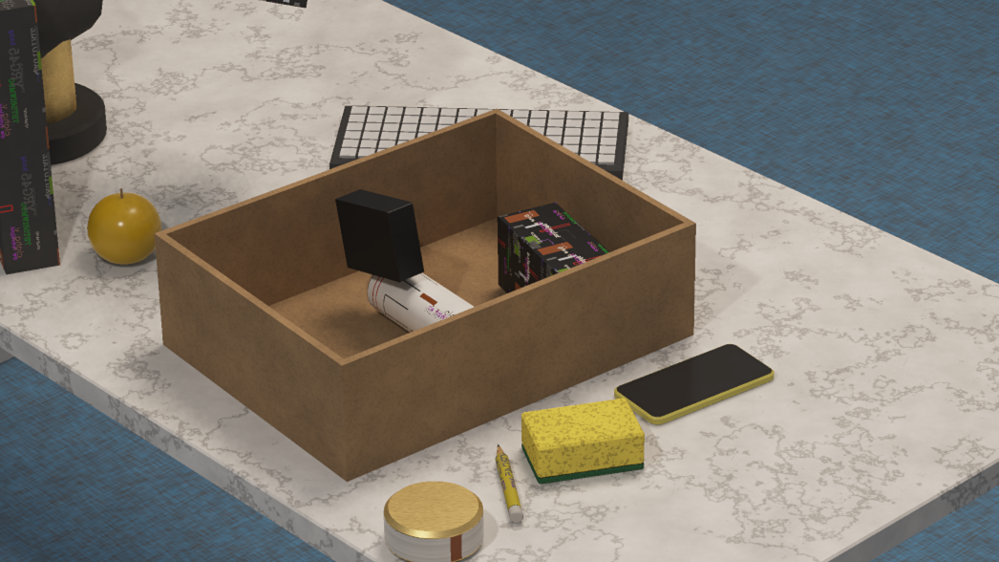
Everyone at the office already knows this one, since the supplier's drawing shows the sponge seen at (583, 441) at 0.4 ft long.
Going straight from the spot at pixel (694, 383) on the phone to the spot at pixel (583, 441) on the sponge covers 0.7 ft.
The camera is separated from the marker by 10.7 ft.
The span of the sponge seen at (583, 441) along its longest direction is 0.4 ft.
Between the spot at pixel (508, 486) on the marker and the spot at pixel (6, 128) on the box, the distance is 2.4 ft.
